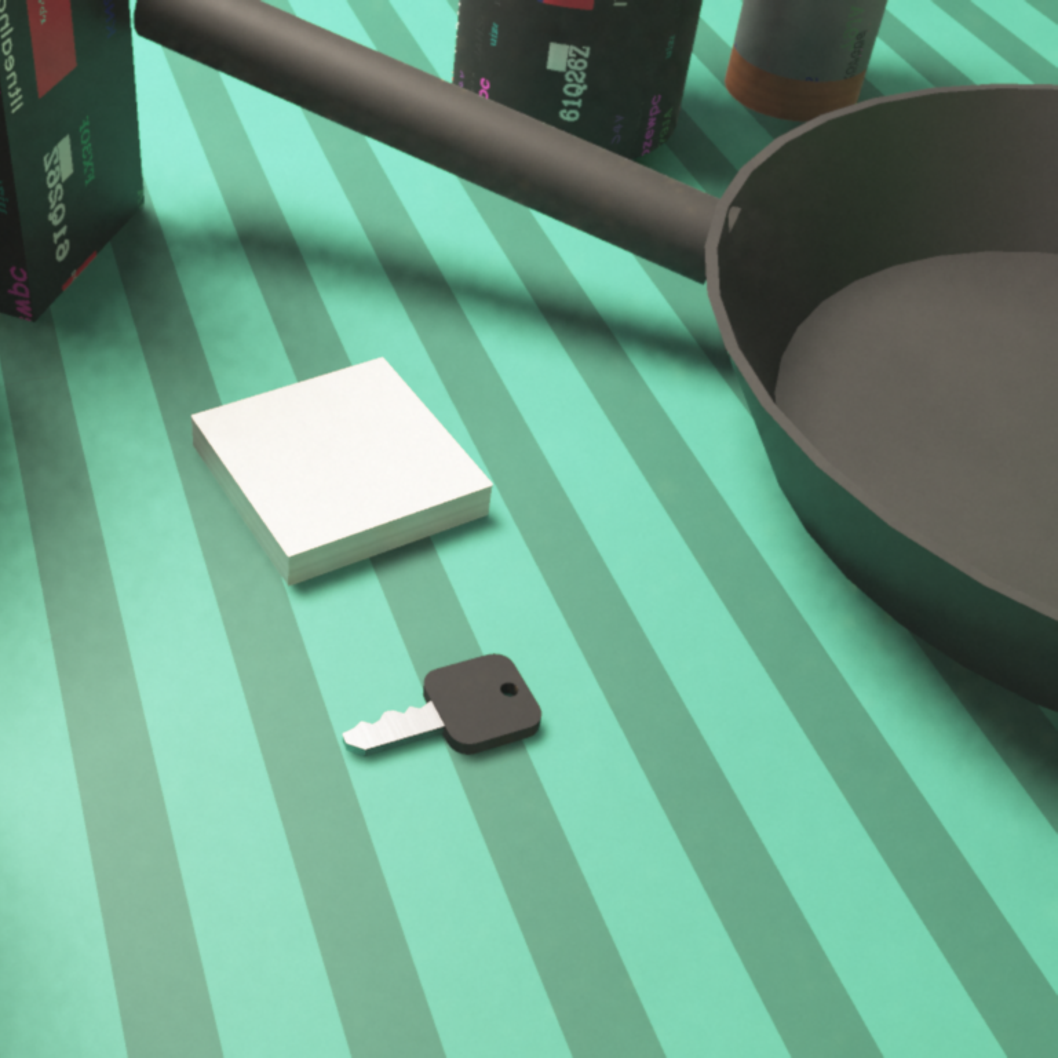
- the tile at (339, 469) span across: 57 millimetres
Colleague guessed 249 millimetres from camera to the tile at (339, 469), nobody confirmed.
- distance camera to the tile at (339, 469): 352 millimetres
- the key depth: 308 millimetres
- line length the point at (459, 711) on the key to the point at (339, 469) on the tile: 74 millimetres
